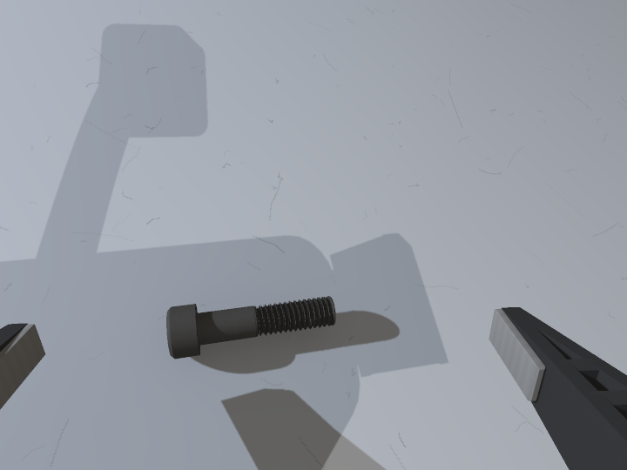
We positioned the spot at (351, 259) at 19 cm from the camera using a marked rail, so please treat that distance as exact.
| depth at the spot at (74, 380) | 15 cm |
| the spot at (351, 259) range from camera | 19 cm |
